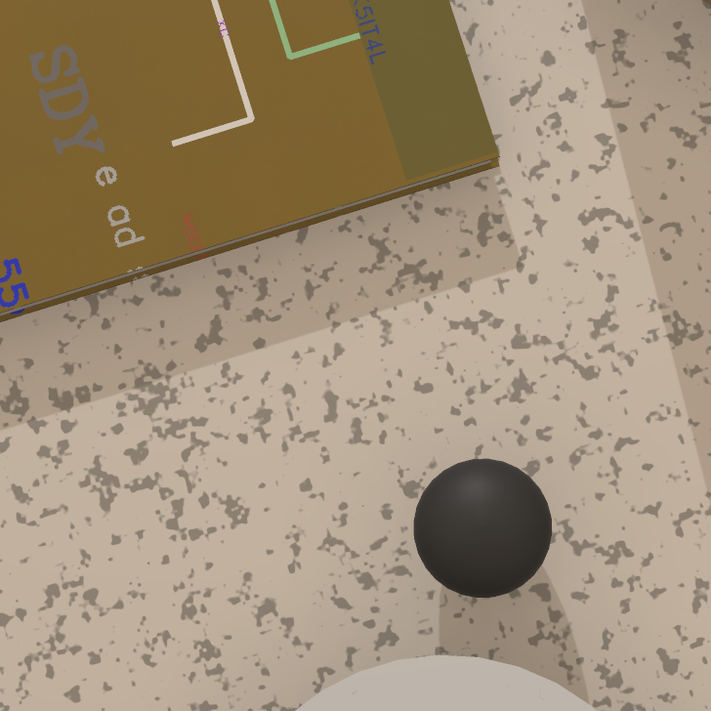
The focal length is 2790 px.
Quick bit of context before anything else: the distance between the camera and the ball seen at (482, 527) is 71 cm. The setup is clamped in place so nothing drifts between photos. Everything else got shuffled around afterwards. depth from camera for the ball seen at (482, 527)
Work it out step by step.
Depth ≈ 71.0 cm (from the question)
Answer: 71.0 cm
